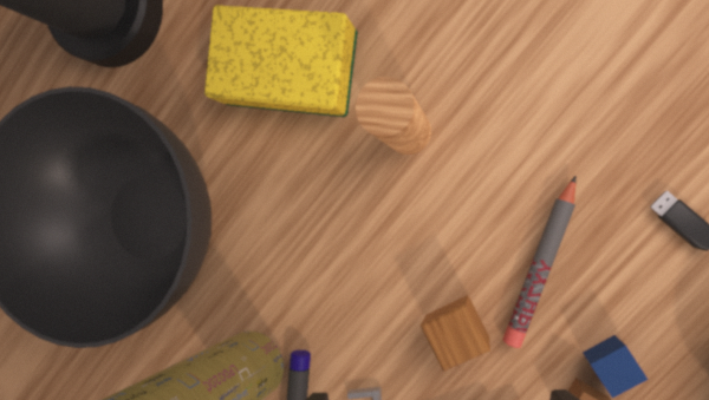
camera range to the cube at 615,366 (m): 0.247
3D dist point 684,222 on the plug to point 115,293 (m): 0.406
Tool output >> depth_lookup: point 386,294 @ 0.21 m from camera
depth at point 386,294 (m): 0.21
